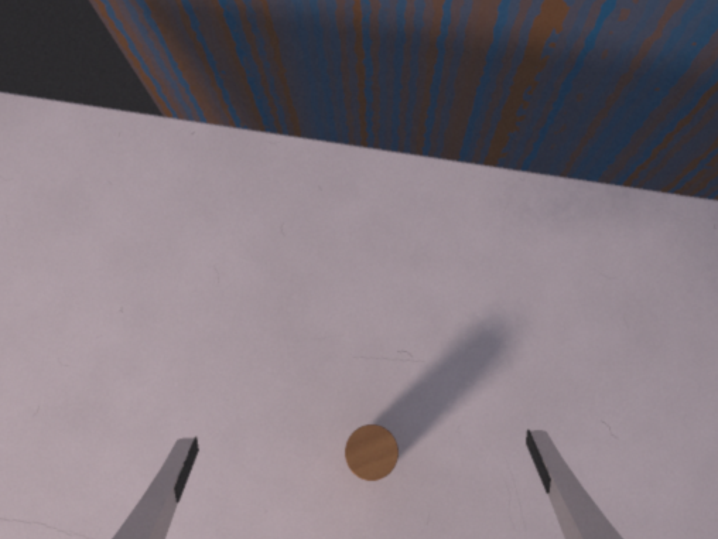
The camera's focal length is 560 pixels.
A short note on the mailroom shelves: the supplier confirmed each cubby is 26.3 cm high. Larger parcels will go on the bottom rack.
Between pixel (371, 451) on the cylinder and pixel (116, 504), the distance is 13.9 cm.
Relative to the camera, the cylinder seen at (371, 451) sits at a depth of 23 cm.
